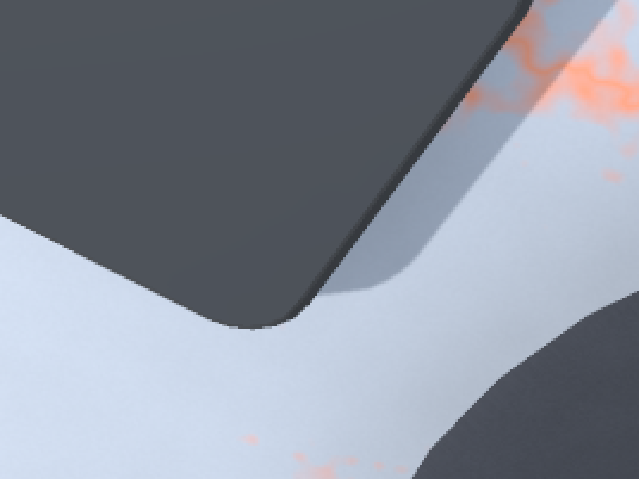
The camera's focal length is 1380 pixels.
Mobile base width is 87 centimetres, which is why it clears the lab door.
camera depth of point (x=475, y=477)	20.1 centimetres
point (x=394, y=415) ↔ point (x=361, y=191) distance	4.8 centimetres
